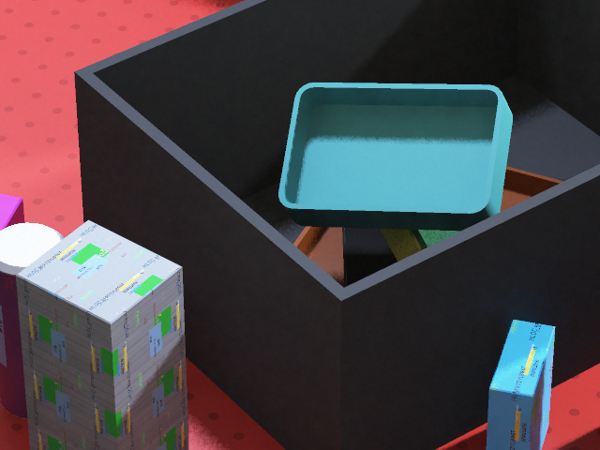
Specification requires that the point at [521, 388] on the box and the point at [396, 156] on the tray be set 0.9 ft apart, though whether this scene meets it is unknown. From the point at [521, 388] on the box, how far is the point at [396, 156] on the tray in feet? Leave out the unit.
0.7
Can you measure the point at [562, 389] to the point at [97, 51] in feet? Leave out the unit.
1.7
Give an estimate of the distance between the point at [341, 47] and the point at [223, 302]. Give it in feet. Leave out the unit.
0.9
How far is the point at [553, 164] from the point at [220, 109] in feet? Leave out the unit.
0.9
